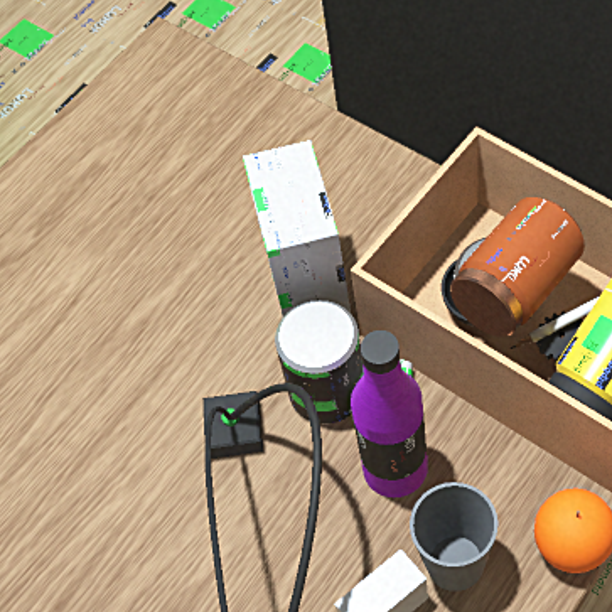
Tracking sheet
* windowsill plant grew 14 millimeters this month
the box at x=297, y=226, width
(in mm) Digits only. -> 63
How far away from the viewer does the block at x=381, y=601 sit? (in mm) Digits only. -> 1127
